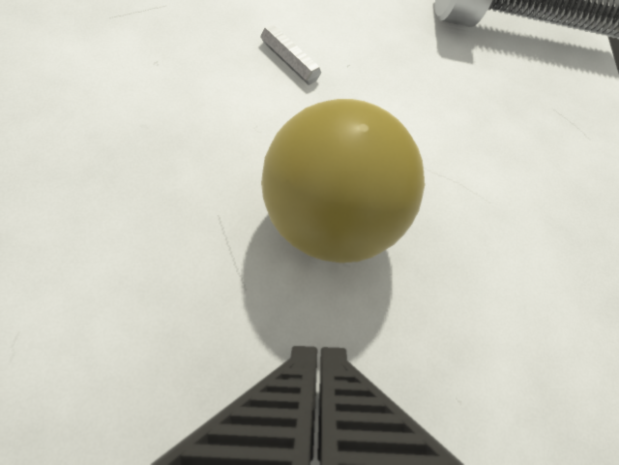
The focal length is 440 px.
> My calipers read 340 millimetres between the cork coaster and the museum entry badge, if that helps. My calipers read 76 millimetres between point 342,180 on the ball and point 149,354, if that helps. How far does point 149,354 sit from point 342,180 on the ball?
76 millimetres
